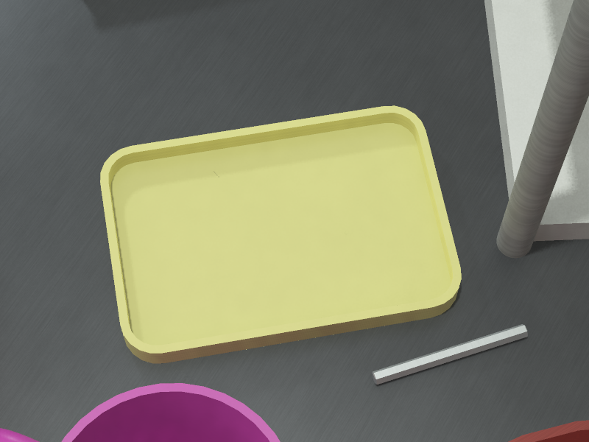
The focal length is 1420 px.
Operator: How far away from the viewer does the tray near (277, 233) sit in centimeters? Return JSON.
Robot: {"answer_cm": 59.1}
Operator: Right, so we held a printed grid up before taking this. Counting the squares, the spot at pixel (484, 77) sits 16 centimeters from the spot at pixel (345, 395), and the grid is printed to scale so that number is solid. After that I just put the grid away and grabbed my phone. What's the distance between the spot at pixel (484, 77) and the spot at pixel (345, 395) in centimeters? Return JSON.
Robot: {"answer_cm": 16}
